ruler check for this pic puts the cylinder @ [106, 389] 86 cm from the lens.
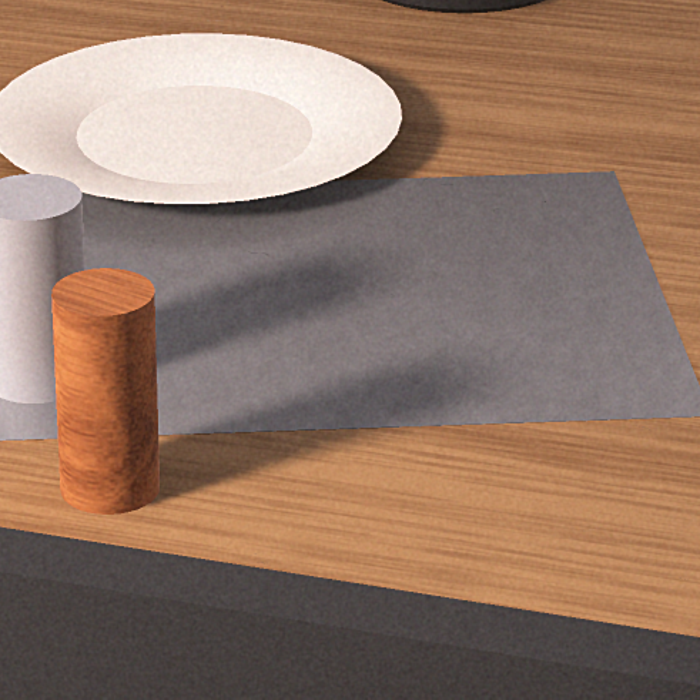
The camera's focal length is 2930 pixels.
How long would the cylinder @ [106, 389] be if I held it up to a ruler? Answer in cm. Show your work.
Depth ≈ 86.0 cm (given)
Opposite edges: (102, 268), (109, 513)
Apparent size = √((109 − 102)² + (513 − 268)²) = 245 px
Actual size = depth × apparent size ÷ focal length = 86.0 × 245 ÷ 2930 = 7.2 cm
